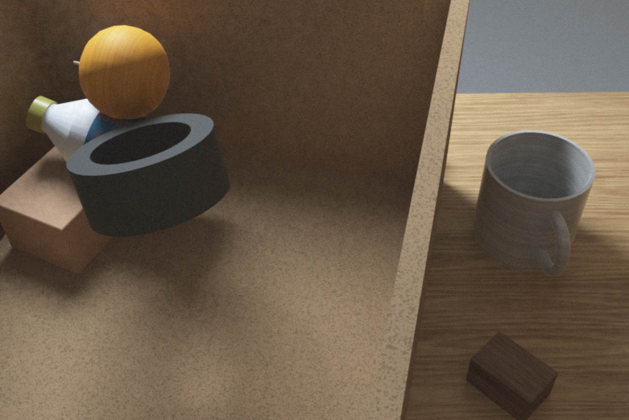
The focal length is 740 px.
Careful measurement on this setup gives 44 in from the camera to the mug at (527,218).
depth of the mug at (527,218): 44 in.
